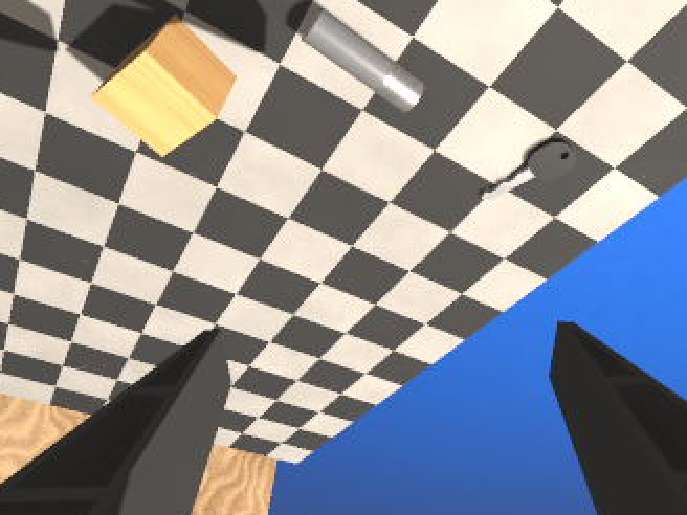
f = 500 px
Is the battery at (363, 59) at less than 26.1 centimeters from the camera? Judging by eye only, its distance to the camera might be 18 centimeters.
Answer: Yes
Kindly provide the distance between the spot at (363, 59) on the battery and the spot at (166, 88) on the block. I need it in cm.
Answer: Approximately 7.2 centimeters
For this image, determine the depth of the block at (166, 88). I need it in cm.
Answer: Approximately 18.2 centimeters
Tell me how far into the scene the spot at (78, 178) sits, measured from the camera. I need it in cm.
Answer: Approximately 26.2 centimeters
